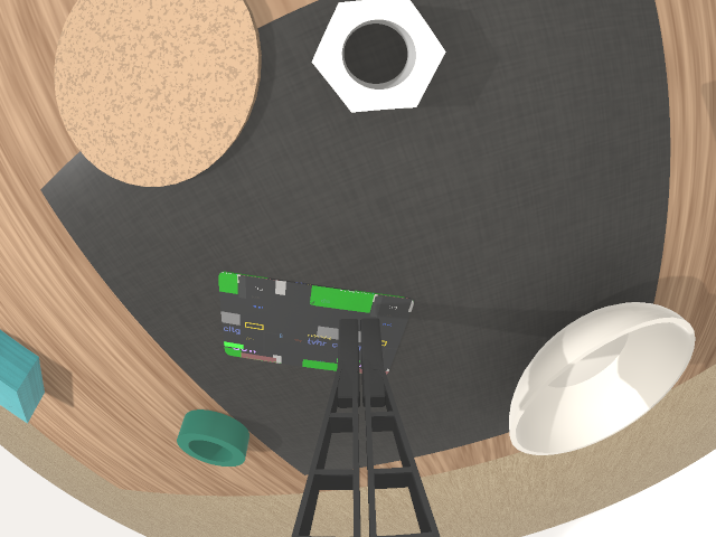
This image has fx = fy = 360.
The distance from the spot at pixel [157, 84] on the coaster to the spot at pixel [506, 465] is 2088mm.
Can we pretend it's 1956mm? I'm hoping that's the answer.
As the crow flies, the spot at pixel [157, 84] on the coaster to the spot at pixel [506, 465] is 2088mm.
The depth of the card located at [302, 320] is 162mm.
